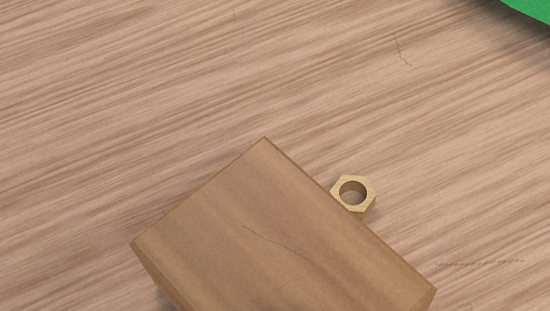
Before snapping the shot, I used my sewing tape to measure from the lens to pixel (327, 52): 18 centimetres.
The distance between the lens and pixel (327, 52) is 18 centimetres.
